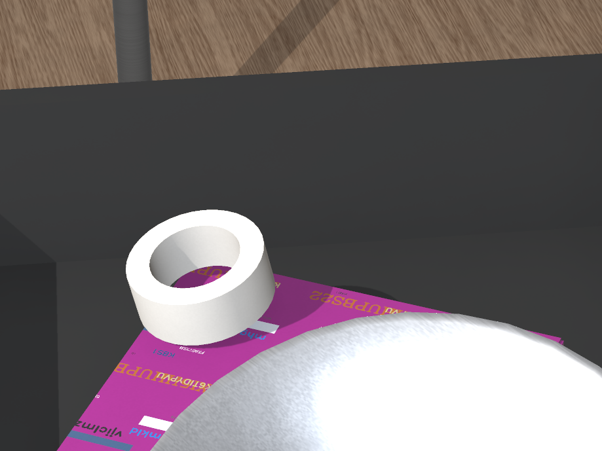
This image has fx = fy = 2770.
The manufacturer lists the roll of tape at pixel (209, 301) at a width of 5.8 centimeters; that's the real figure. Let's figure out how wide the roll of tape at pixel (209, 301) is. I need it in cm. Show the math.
True size ≈ 5.8 cm (from the question)
Answer: 5.8 cm
